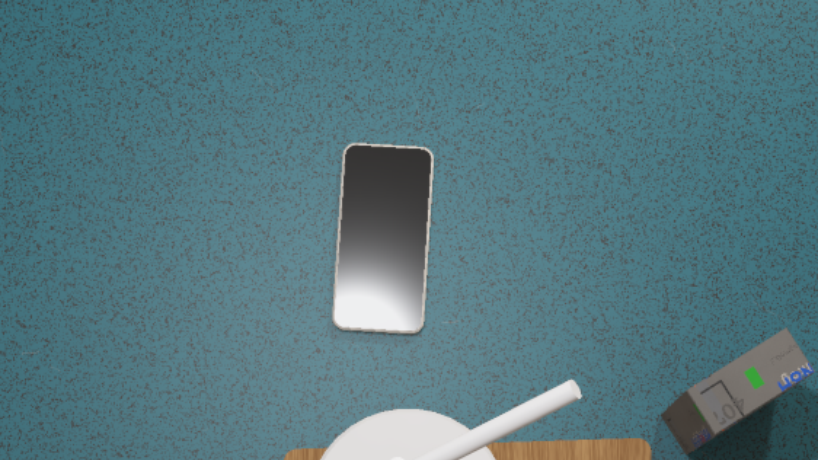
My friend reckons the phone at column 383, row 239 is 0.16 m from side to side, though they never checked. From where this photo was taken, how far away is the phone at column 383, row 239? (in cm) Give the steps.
True span ≈ 7.2 cm
Endpoints: (338, 236), (428, 241)
Span in pixels = sqrt((428 - 338)^2 + (241 - 236)^2) = 90 px
Focal length ≈ 2040 px
Distance from the camera = focal length * true span / span in pixels = 2040 * 7.2 / 90 = 163.2 cm
